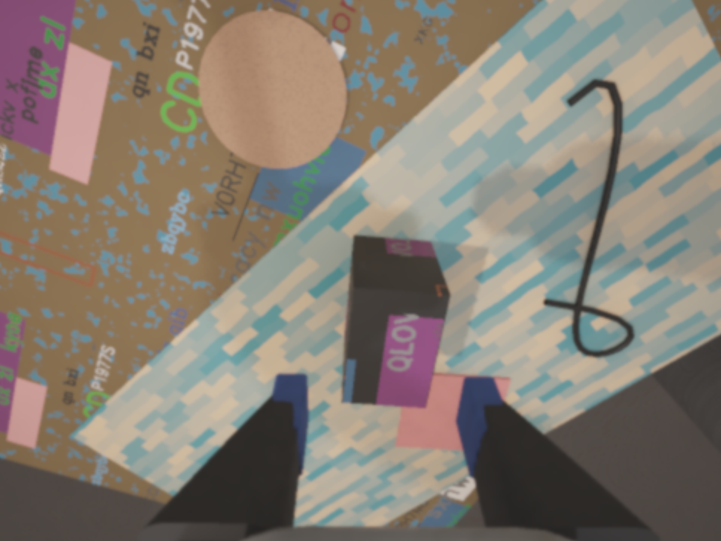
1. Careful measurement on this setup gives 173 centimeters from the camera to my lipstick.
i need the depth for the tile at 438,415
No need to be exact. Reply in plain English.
That's 38 centimeters.
